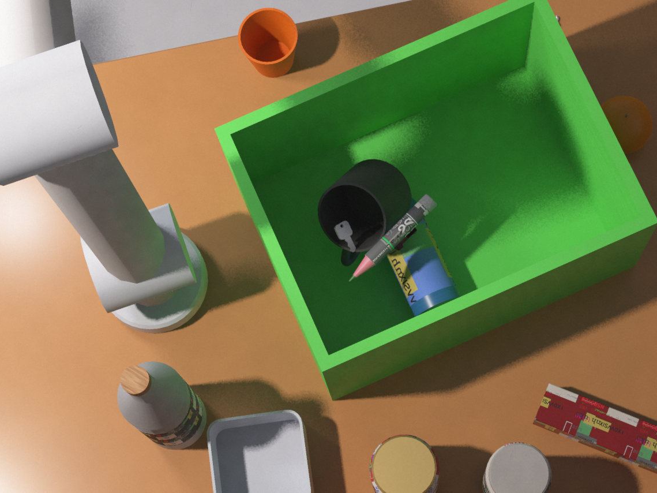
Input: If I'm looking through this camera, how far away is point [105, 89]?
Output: 2.2 metres
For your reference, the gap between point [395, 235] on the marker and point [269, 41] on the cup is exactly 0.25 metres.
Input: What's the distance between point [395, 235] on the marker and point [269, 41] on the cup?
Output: 0.25 metres
